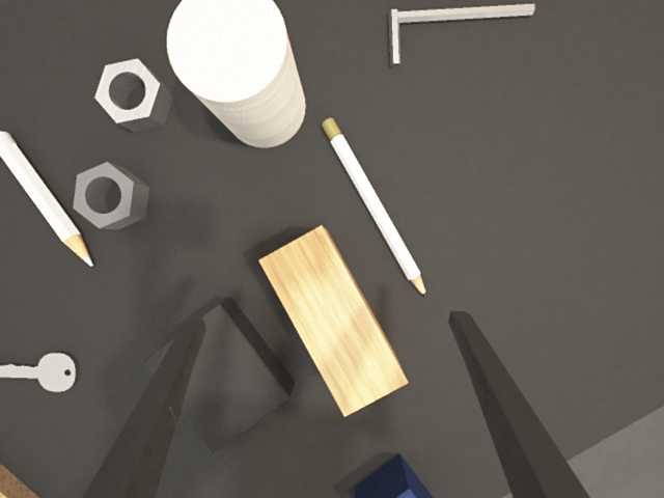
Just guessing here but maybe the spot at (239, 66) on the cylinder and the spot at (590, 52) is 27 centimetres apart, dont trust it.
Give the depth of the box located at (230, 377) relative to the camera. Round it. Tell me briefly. The box located at (230, 377) sits 20 centimetres from the camera.
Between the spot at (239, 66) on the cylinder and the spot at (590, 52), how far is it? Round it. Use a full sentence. The spot at (239, 66) on the cylinder and the spot at (590, 52) are 20 centimetres apart.
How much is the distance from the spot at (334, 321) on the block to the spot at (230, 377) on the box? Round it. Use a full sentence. The vector from the spot at (334, 321) on the block to the spot at (230, 377) on the box has a length of 7 centimetres.
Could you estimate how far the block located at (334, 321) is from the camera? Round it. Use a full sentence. Seen from the camera, the block located at (334, 321) lies at a depth of 17 centimetres.
